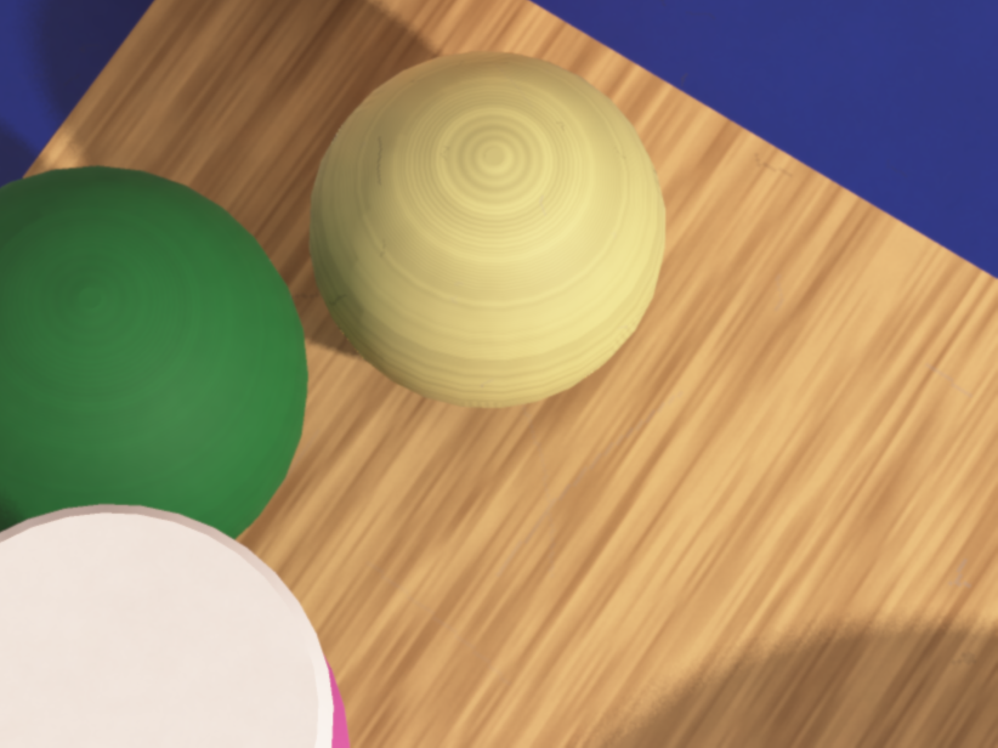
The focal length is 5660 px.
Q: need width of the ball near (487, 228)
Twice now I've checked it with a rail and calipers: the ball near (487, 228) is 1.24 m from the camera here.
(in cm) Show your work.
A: Depth ≈ 124.0 cm (given)
Endpoints: (310, 229), (664, 229)
Size in the image = 664 - 310 = 354 px
Actual size = depth · size in the image / focal length = 124.0 · 354 / 5660 = 7.8 cm
